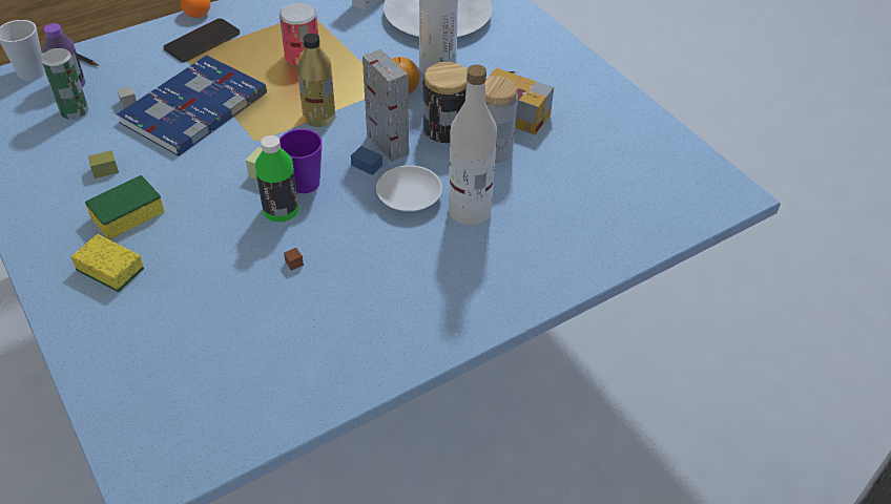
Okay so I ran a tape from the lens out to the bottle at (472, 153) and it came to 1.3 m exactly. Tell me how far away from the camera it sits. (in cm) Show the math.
Depth: about 130.0 cm (your figure)
Answer: 130.0 cm
